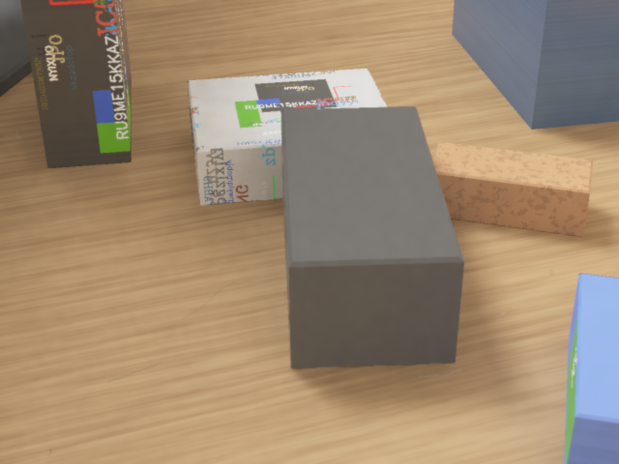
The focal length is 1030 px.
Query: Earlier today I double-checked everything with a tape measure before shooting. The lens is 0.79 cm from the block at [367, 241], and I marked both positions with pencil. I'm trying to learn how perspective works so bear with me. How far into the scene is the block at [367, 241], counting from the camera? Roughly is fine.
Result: It looks closer to 33 cm, so I'd double-check that 0.79 cm.
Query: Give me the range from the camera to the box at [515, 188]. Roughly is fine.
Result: The depth is 41 cm.
